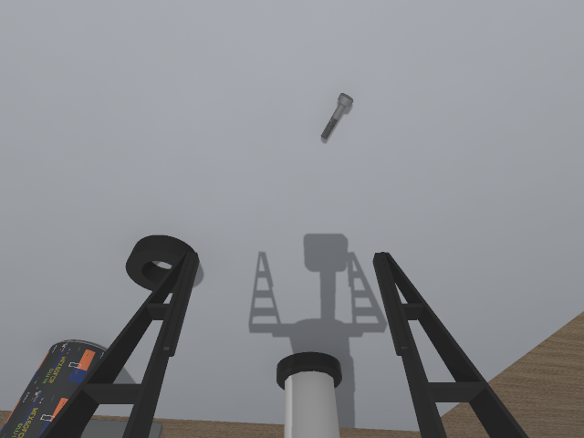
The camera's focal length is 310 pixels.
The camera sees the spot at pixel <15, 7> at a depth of 0.169 meters.
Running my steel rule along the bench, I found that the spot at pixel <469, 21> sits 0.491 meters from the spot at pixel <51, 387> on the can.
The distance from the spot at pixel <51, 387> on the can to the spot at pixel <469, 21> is 0.491 meters.
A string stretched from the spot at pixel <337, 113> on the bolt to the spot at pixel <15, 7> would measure 0.186 meters.
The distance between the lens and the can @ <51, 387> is 0.34 meters.
